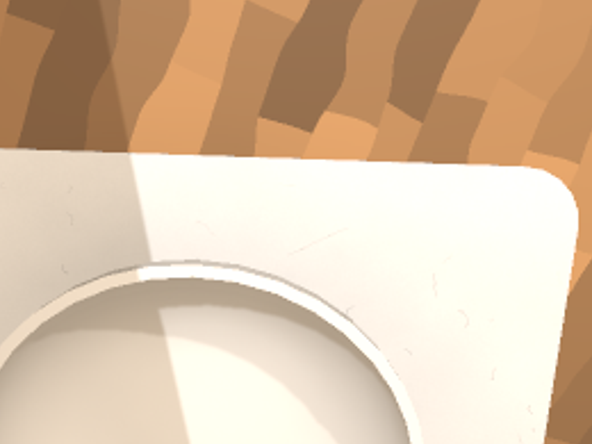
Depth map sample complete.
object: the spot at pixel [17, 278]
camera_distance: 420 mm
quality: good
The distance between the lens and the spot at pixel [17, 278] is 420 mm.
